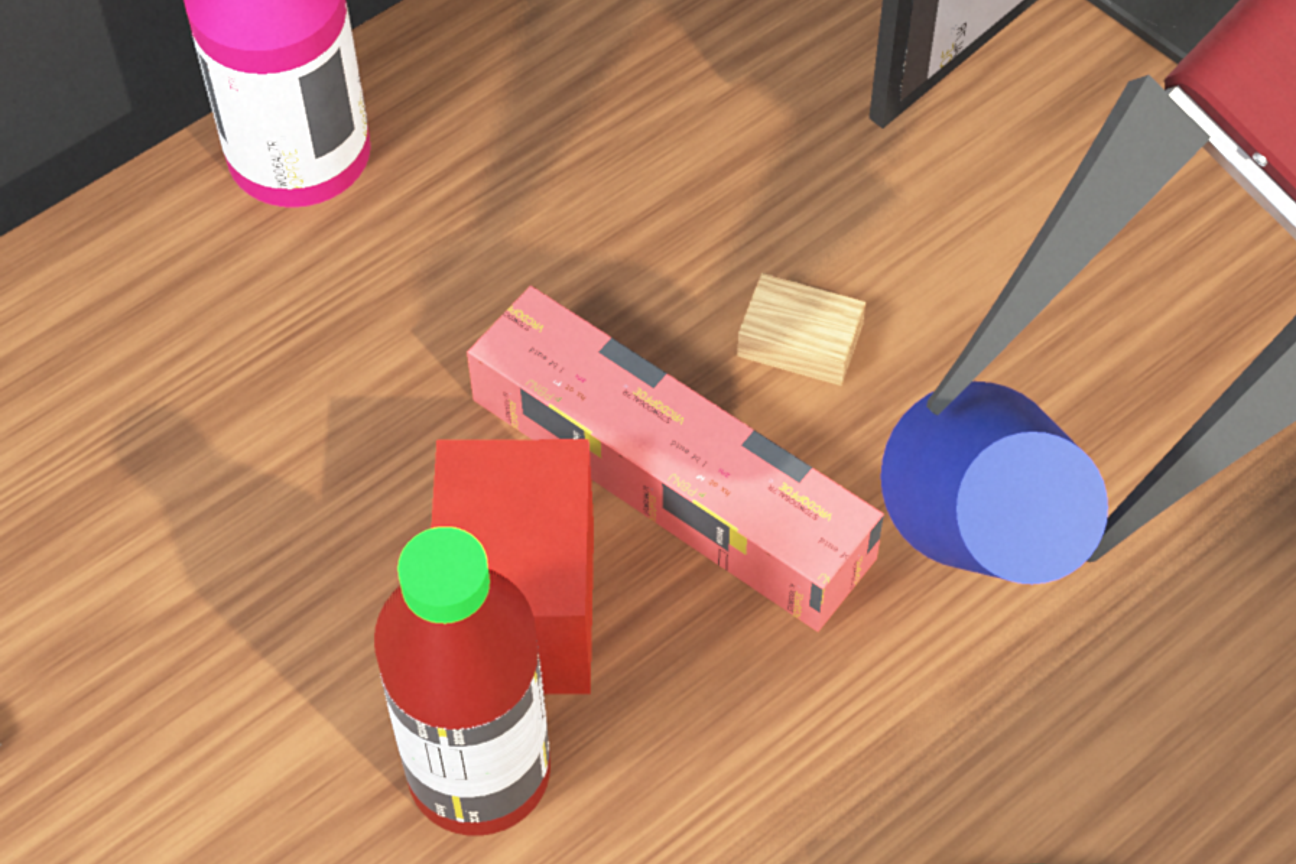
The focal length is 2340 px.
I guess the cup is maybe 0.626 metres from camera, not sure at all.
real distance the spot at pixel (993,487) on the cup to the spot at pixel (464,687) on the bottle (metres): 0.219
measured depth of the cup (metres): 0.704
